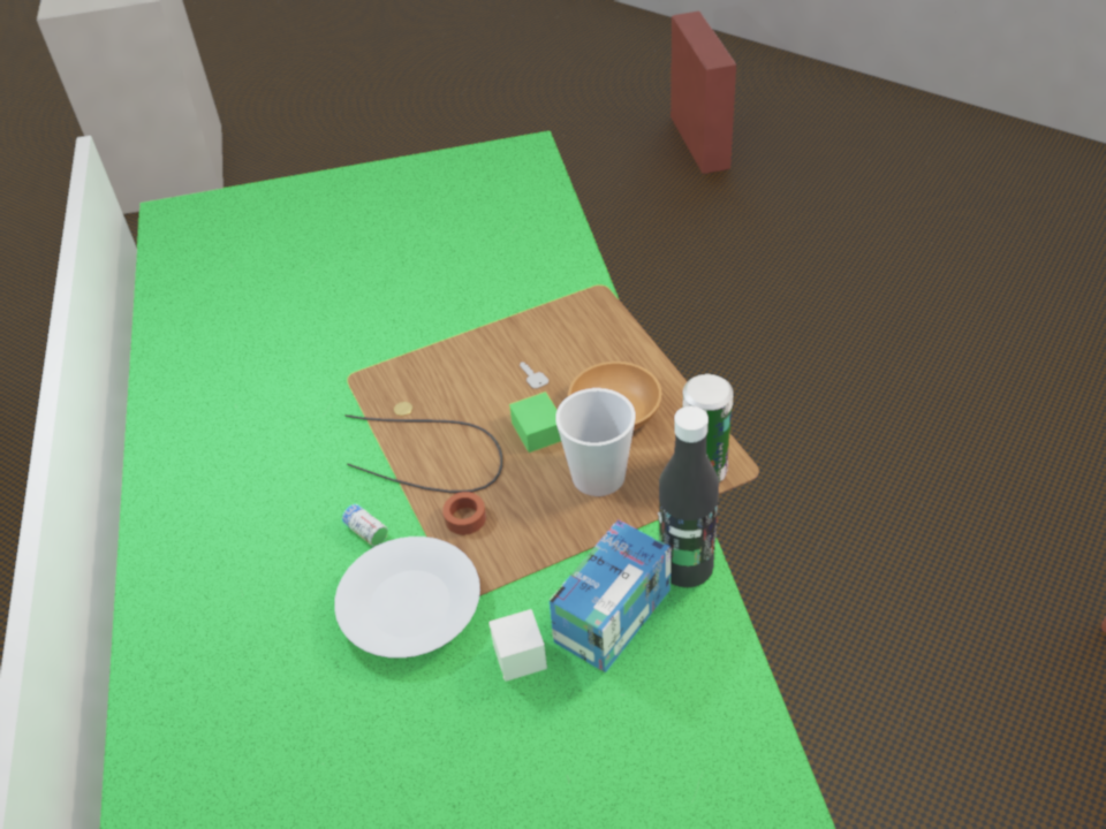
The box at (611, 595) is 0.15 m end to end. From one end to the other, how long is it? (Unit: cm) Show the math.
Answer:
Physical size = 15.0 cm (your figure)
Answer: 15.0 cm
